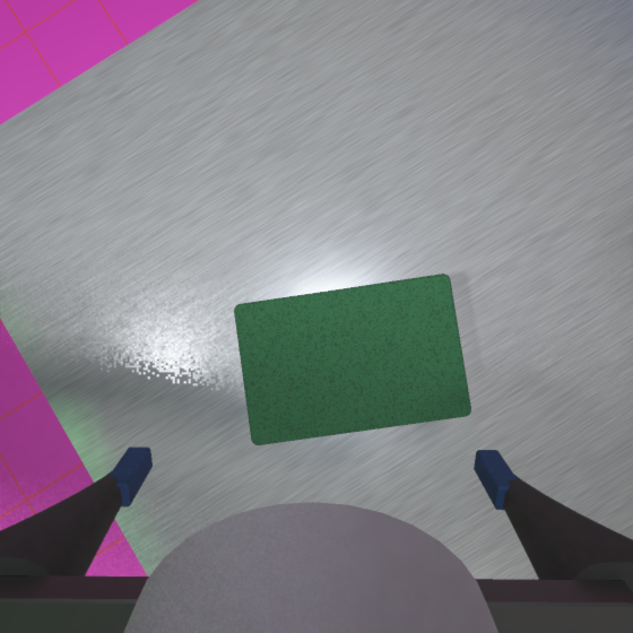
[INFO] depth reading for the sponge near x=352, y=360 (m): 0.18
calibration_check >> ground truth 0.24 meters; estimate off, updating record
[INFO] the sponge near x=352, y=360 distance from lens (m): 0.24
